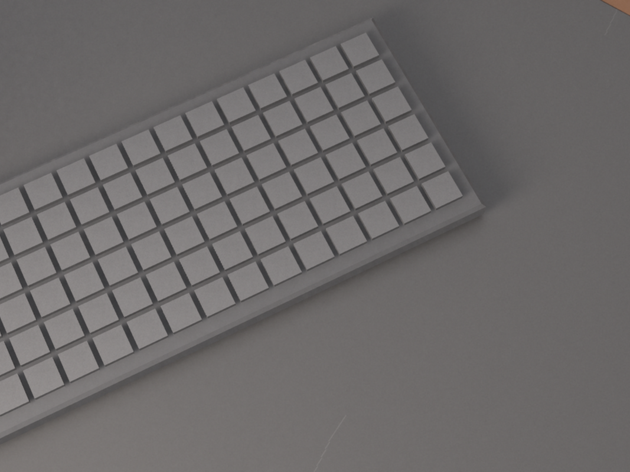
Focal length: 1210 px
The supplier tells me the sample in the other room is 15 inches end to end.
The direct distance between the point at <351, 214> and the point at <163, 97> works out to 5.2 inches.
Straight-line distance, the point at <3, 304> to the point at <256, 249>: 5.2 inches.
